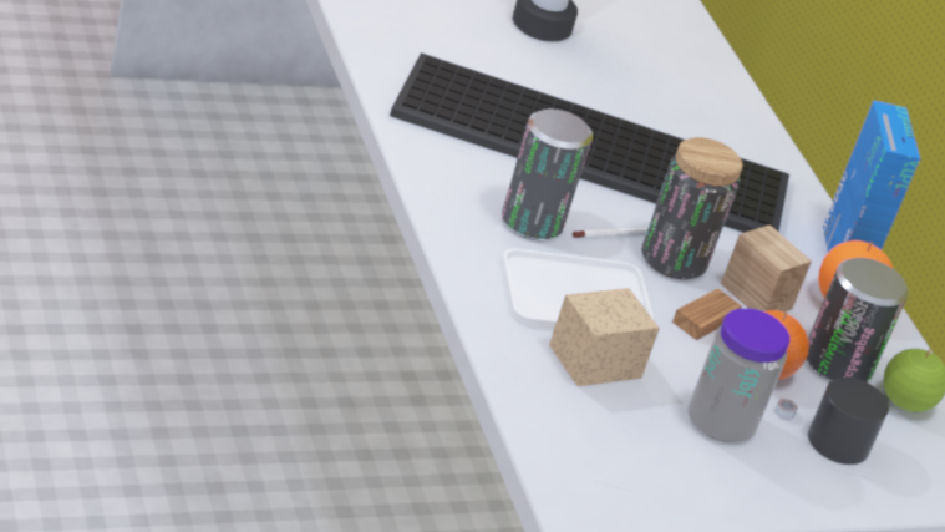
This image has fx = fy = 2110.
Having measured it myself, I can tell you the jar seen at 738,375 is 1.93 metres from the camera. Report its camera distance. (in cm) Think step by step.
Depth ≈ 193.0 cm (as stated)
No estimate is needed, so the answer is 193.0 cm.
